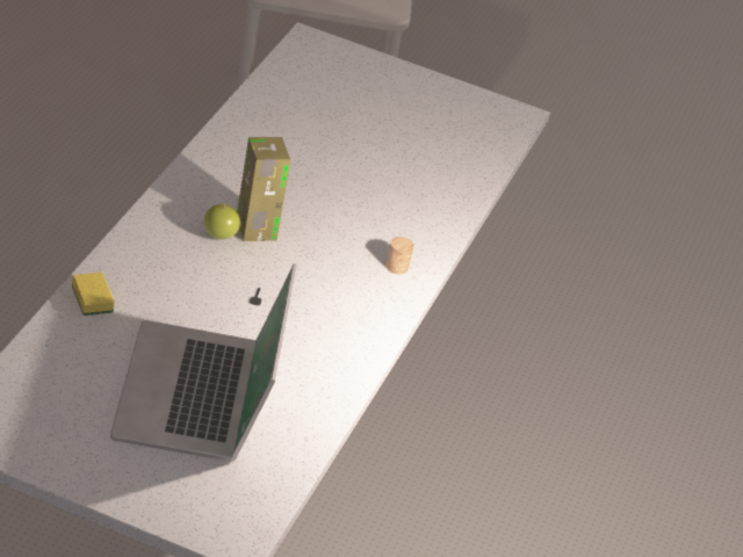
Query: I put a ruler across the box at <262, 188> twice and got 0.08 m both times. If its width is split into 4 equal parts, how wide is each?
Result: 0.02 m.
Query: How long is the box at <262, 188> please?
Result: About 0.19 m.
